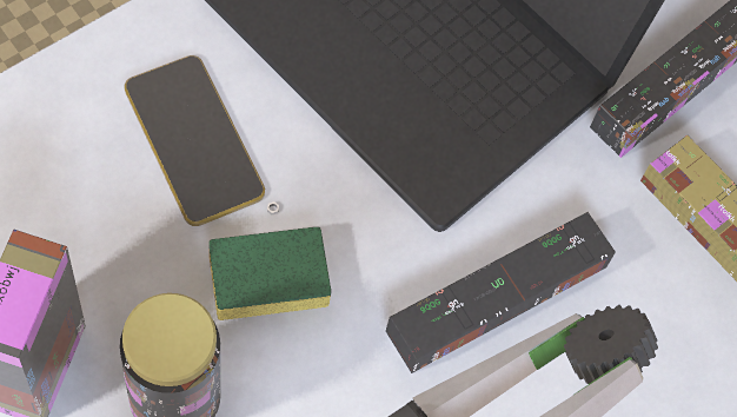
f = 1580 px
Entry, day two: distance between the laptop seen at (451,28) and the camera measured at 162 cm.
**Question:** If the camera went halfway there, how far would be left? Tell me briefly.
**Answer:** That comes to 81 cm.

